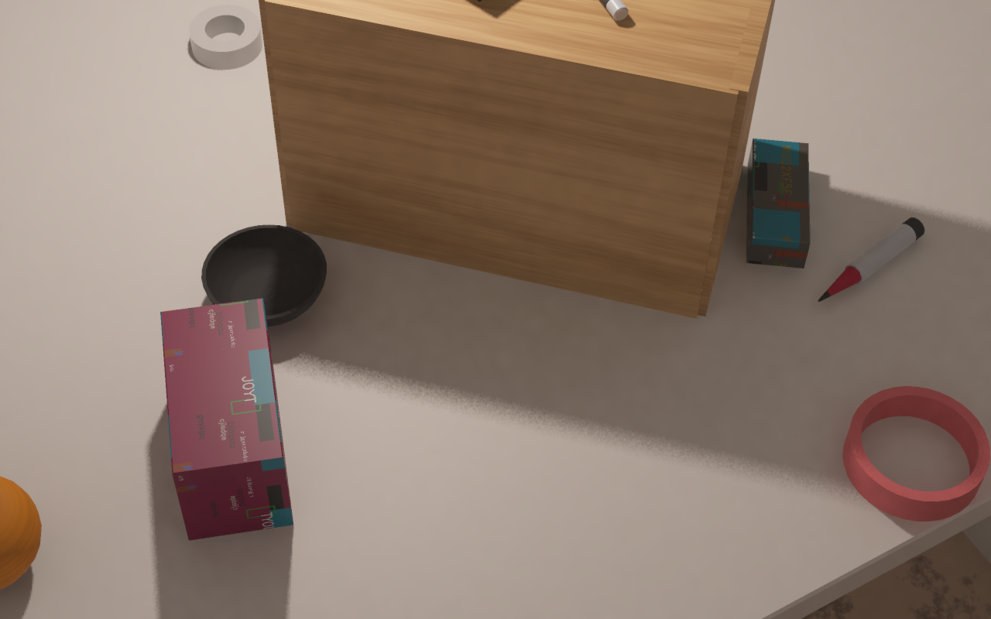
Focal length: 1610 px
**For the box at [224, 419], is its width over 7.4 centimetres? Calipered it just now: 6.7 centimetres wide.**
No

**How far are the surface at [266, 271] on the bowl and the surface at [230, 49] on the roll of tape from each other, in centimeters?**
22.4 centimetres

